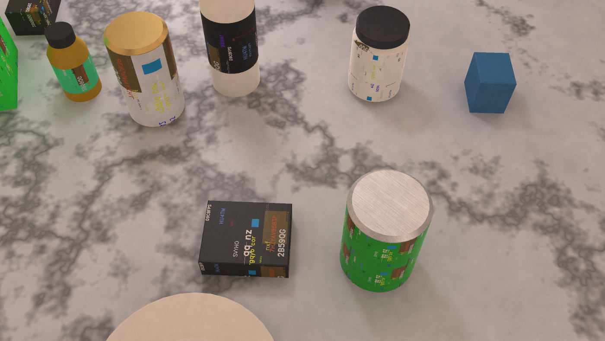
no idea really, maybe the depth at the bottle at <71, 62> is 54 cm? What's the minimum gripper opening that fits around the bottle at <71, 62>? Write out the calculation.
Distance from the camera ~ 66.0 cm
Opposite edges: (53, 70), (89, 53)
Size in pixels = sqrt((89 - 53)**2 + (70 - 53)**2) = 40 px
Focal length ~ 580 px
True size = distance from the camera * size in pixels / focal length = 66.0 * 40 / 580 = 4.6 cm
